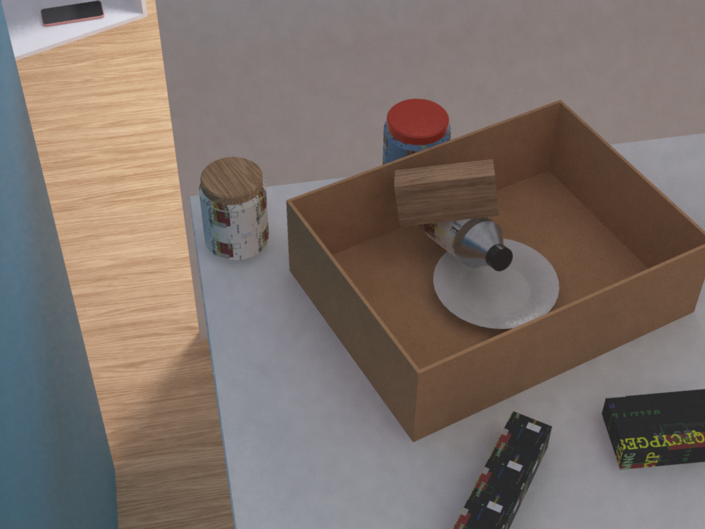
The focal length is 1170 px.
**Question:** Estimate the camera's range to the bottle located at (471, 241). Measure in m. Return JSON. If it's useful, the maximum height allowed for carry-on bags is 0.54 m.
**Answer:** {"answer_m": 1.39}

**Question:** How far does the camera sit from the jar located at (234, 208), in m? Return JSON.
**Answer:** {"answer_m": 1.41}

